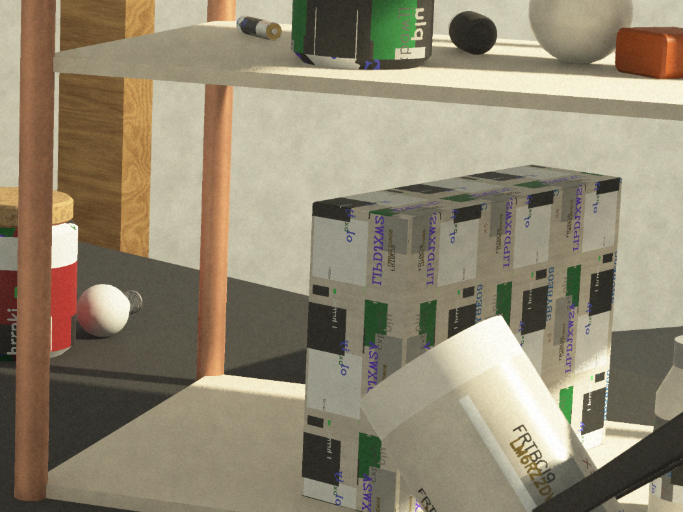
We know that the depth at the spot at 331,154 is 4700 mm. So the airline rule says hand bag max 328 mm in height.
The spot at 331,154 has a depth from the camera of 4700 mm.
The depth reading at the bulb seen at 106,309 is 1532 mm.
